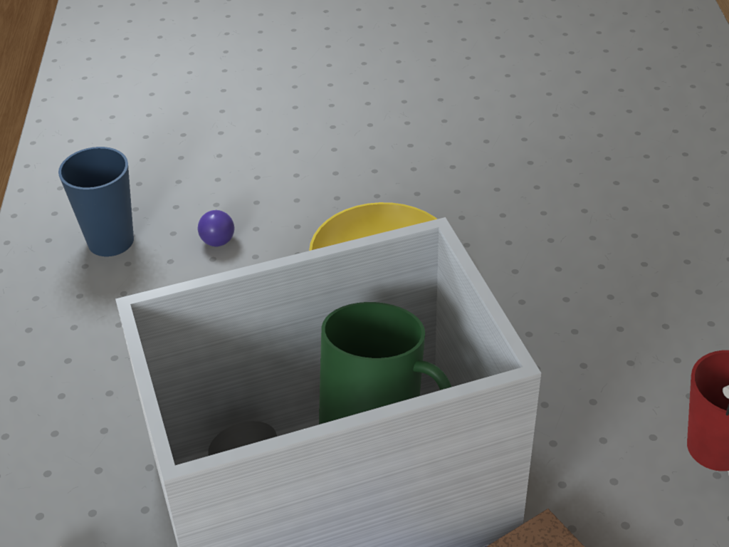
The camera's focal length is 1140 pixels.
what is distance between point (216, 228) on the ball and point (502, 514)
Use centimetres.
49.6
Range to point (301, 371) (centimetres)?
108.5
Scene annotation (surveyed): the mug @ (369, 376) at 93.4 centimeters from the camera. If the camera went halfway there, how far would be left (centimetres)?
46.7
